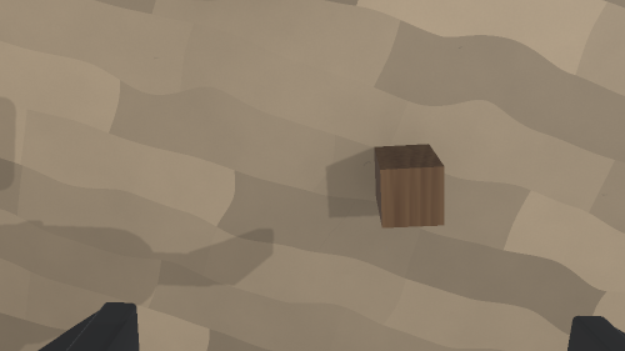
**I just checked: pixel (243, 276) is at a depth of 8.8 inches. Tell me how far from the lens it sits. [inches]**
8.8 inches

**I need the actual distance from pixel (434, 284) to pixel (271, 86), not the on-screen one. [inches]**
about 4.5 inches

